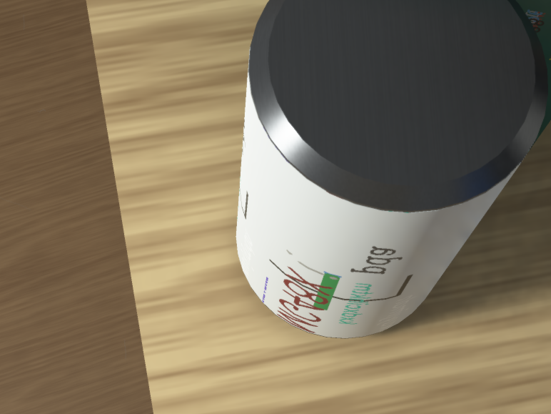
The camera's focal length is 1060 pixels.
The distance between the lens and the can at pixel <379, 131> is 22 centimeters.
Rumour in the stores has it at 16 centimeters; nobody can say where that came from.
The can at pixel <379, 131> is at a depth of 22 centimeters.
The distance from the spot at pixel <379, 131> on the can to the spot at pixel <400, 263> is 5 centimeters.
